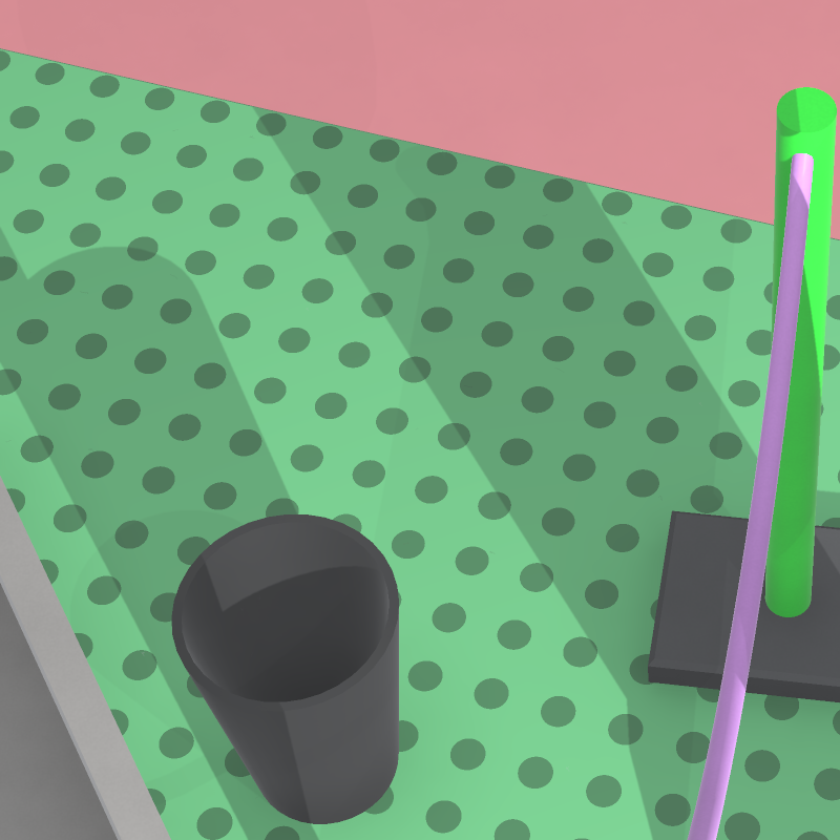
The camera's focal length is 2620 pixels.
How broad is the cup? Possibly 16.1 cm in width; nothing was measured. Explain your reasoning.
Distance ≈ 78.2 cm
Endpoints: (186, 669), (398, 669)
Size in pixels = 398 - 186 = 212 px
Physical size = distance × size in pixels / focal length = 78.2 × 212 / 2620 = 6.3 cm
